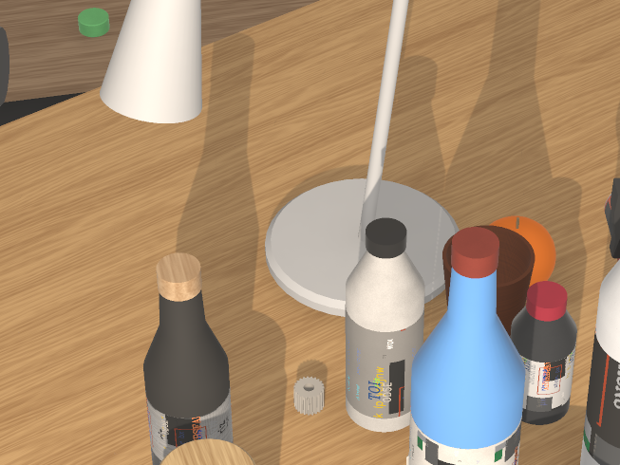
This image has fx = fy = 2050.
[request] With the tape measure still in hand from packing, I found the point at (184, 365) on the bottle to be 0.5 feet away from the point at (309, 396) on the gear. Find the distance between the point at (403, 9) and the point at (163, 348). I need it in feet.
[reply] 0.9
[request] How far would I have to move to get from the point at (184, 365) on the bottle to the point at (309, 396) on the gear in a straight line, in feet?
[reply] 0.5
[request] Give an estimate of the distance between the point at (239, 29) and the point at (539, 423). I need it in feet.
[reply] 4.5
